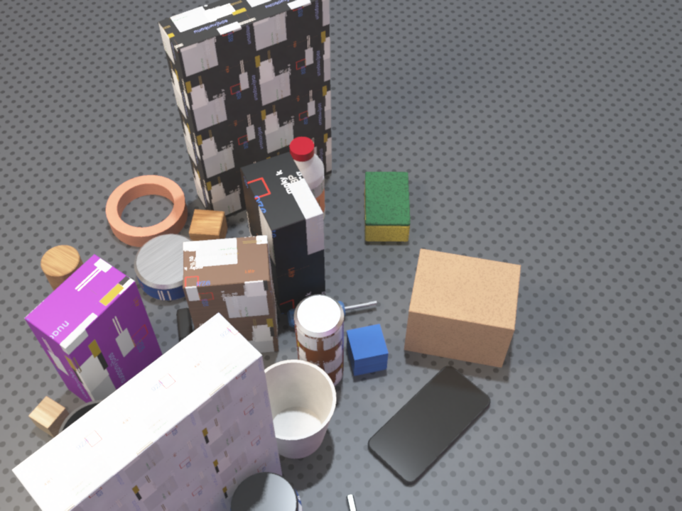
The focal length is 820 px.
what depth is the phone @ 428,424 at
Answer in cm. 92.9 cm
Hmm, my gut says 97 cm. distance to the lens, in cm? 92.9 cm
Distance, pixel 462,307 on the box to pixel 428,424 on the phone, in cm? 13.9 cm
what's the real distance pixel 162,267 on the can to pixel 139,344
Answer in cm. 12.8 cm
